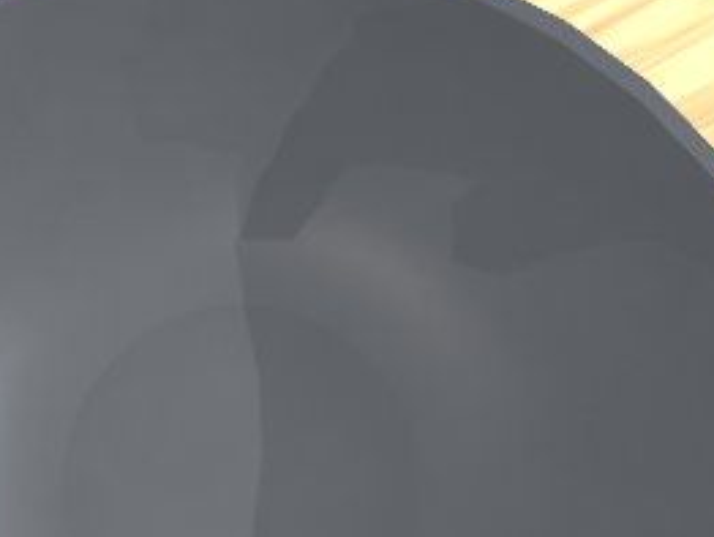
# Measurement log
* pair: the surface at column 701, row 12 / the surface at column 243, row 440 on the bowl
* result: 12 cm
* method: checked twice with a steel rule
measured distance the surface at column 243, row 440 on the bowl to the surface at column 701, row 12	12 cm
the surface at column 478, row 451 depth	17.3 cm
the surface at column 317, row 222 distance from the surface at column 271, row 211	0.8 cm
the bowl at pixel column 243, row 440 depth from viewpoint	16.8 cm
